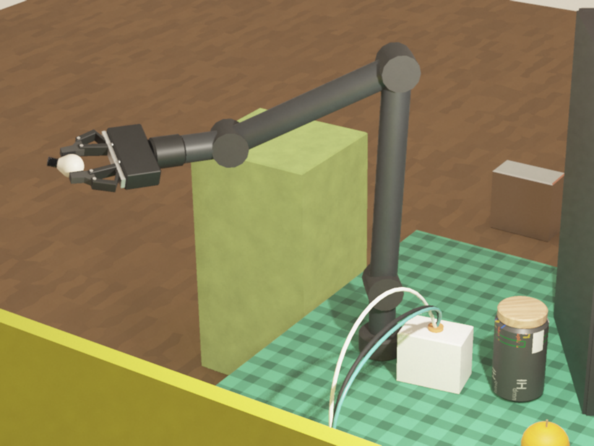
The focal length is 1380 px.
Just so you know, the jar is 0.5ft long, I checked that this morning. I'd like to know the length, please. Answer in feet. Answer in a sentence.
No need to estimate: it's 0.5ft.
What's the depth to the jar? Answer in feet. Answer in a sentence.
The camera is 6.4ft from the jar.
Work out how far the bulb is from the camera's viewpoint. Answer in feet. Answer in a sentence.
It's 6.3ft away.
